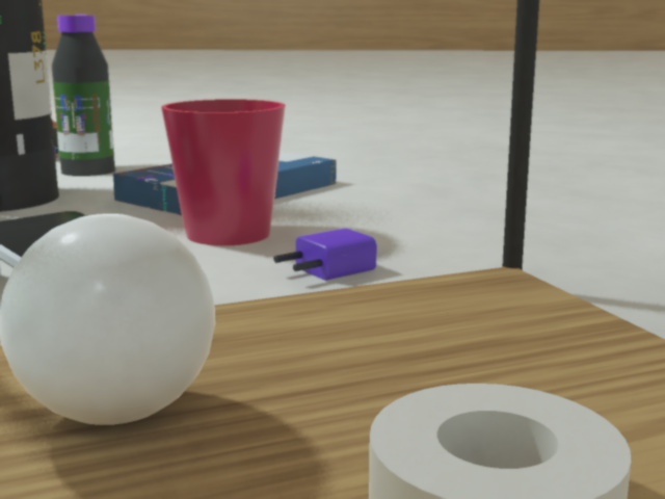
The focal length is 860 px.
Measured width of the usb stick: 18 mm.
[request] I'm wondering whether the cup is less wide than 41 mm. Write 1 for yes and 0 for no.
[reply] 0
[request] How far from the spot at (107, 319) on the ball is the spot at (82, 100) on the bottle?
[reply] 521 mm
